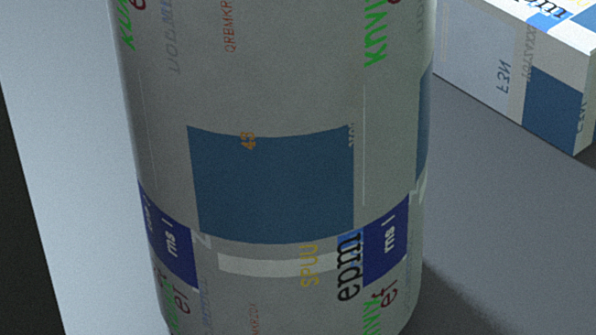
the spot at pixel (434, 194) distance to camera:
12 in
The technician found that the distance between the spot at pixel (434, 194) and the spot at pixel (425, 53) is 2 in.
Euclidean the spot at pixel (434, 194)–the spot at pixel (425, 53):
2 in
